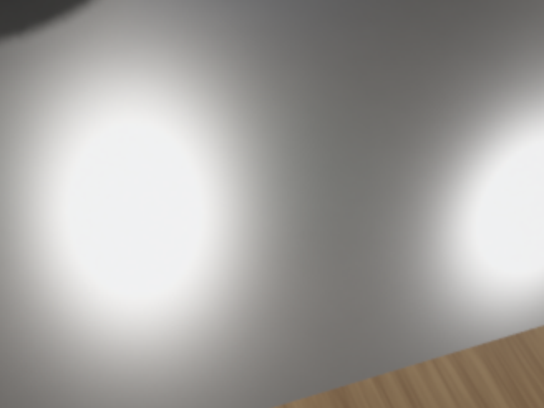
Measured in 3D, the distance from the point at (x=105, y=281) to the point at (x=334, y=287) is 7 cm.
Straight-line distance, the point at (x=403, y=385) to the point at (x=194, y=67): 14.9 cm.
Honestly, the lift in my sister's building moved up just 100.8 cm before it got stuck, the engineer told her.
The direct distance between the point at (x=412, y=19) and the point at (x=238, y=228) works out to 14 cm.
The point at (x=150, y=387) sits 20.1 cm from the camera.
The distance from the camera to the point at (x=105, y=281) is 22.2 cm.
